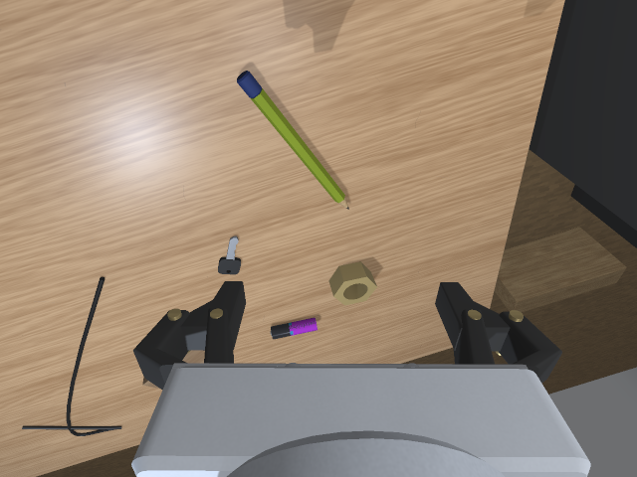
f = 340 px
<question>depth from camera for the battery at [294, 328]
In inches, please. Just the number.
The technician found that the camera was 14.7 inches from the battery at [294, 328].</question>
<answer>14.7</answer>
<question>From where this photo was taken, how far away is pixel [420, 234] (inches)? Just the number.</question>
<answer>13</answer>
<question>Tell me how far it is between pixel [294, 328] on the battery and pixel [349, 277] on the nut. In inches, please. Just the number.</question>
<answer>3.8</answer>
